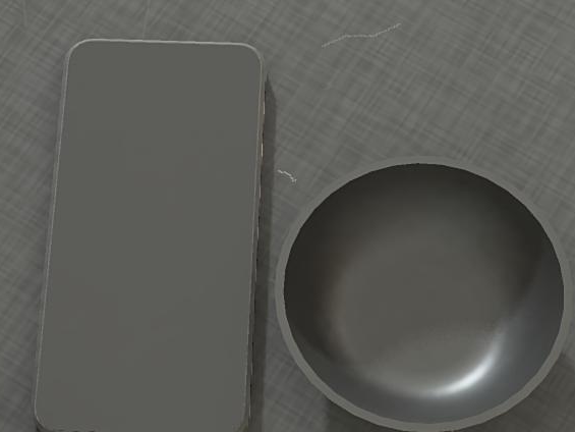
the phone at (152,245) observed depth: 67.1 centimetres
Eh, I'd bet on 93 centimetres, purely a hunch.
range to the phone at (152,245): 67.1 centimetres
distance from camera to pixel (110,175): 68.3 centimetres
